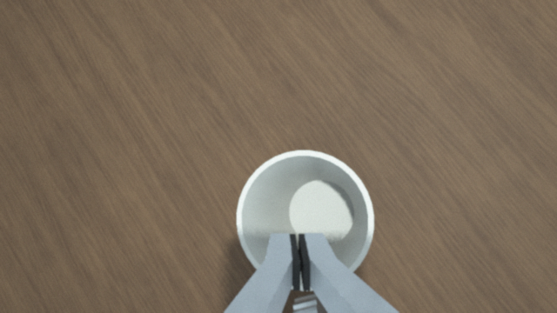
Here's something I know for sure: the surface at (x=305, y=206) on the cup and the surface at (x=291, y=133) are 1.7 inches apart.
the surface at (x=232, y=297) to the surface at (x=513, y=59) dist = 7.9 inches
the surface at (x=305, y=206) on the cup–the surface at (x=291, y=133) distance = 1.7 inches
